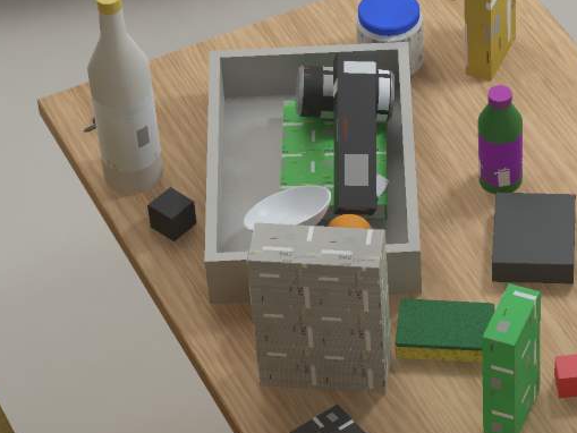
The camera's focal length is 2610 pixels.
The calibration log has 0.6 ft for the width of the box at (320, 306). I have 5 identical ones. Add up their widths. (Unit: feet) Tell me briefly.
That would be 3 ft.

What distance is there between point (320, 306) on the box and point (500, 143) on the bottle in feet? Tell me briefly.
Straight line: 1.5 ft.

